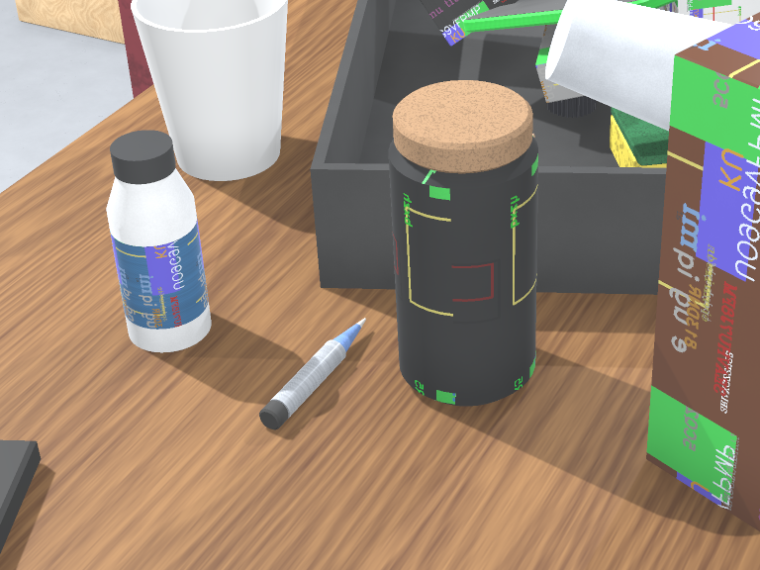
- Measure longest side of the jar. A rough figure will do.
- 15 cm
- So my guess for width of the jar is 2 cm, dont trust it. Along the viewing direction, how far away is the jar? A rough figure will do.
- 64 cm
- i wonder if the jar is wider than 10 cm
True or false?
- false
